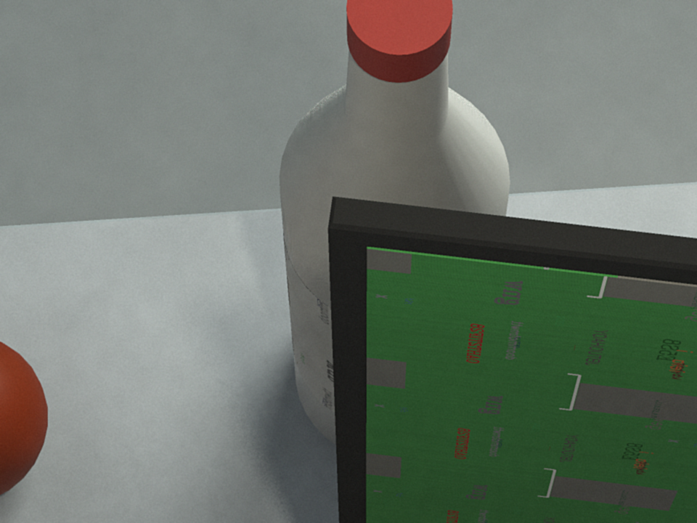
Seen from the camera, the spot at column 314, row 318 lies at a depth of 780 millimetres.
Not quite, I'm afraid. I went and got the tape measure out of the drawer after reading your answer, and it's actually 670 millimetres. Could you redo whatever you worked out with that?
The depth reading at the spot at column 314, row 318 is 670 millimetres.
